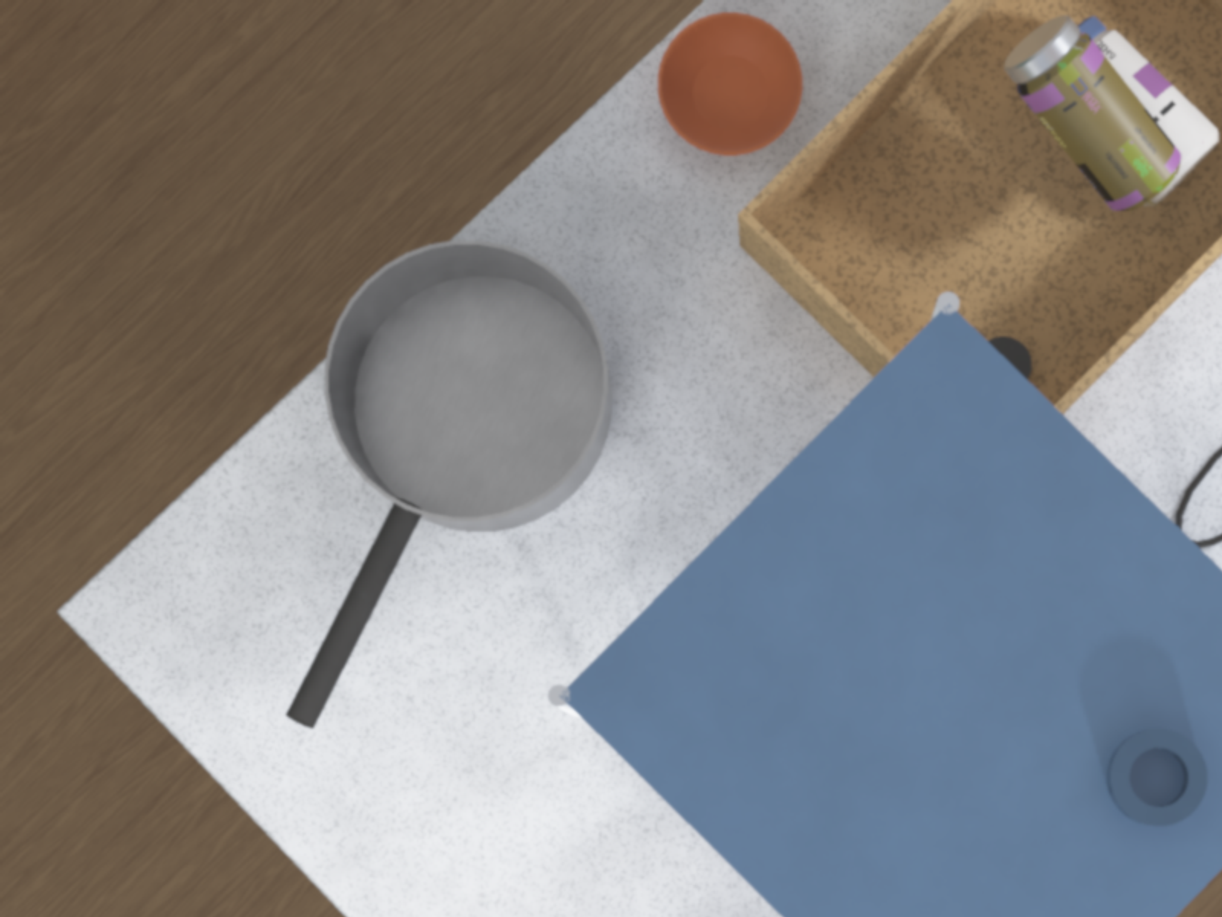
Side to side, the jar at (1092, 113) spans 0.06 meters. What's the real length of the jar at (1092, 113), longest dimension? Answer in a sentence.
The overall length of the jar at (1092, 113) works out to 0.14 meters.
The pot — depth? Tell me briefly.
The depth at the pot is 2.18 meters.
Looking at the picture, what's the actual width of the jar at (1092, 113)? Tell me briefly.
The width of the jar at (1092, 113) is 0.06 meters.
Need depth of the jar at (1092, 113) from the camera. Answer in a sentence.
The range from the camera to the jar at (1092, 113) is 2.04 meters.
